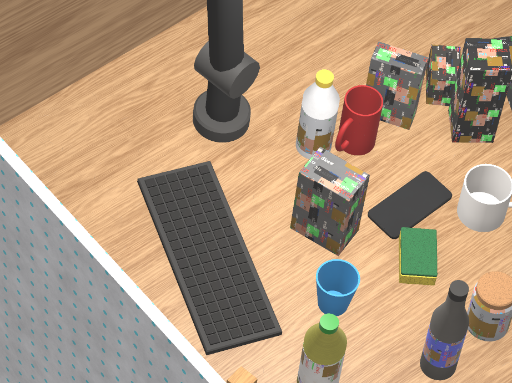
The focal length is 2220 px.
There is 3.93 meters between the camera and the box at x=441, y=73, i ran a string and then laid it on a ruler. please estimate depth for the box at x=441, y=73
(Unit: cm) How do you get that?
Depth = 393.0 cm (from the question)
There's nothing to calculate: the depth is 393.0 cm.
